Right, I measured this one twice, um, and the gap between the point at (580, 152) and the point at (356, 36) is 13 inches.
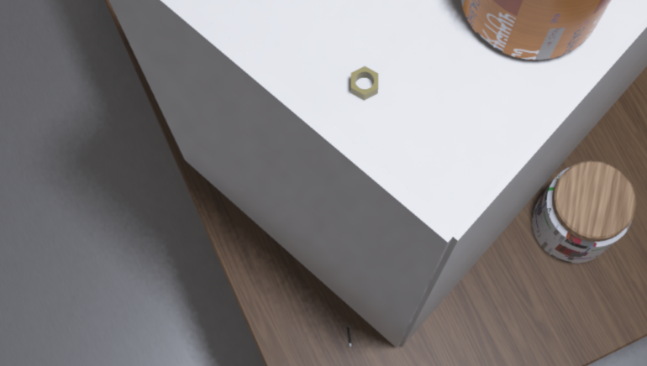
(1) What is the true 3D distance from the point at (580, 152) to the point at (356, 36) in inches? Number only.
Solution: 13
